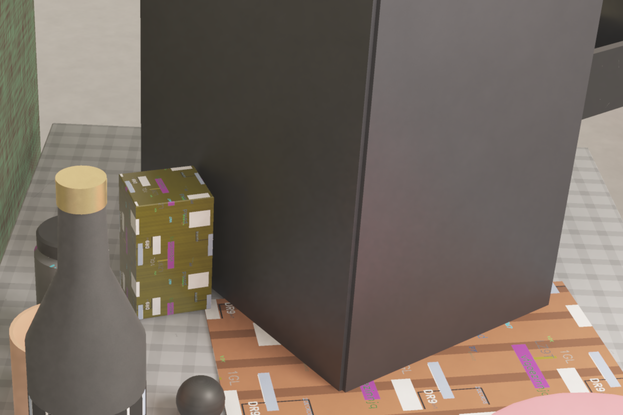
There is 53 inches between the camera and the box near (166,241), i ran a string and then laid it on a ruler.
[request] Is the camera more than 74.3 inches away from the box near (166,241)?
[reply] no
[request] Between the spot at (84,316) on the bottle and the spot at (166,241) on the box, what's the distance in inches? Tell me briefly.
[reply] 16.7 inches
